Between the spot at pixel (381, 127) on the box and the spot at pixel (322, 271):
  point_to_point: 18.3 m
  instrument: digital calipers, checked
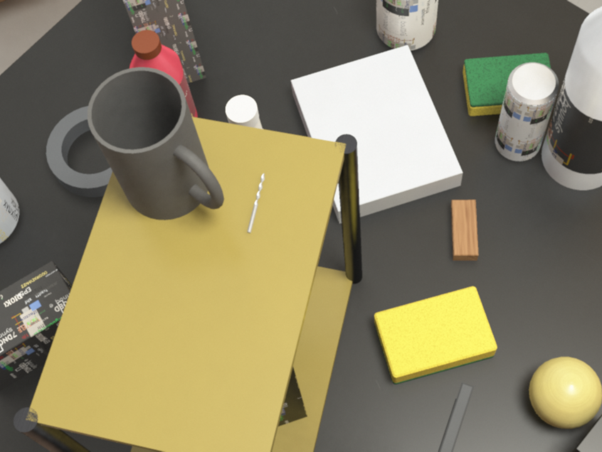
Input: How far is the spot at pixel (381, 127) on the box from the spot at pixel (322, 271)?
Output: Roughly 18.3 centimeters. The 18.3 m figure must have the wrong number or unit.
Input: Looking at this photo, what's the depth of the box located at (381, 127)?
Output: 113 centimeters.
